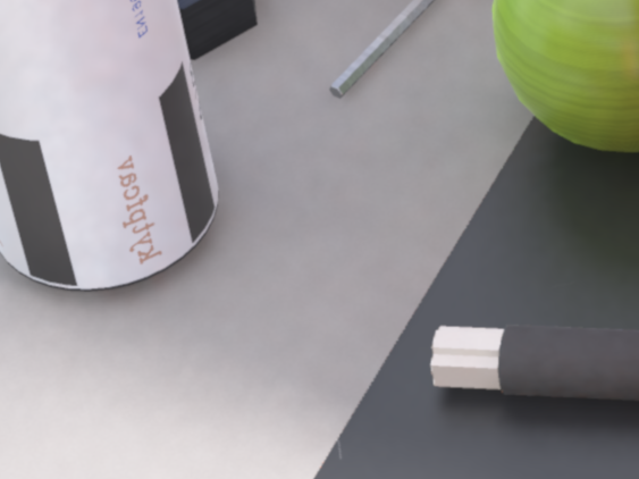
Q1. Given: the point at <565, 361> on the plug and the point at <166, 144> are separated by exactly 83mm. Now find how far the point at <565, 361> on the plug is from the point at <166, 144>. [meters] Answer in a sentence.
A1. It's 0.083 metres, as stated.

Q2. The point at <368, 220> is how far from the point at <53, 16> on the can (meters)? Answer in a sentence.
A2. It comes to 0.085 metres.

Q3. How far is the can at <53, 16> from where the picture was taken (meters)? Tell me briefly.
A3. 0.641 metres.

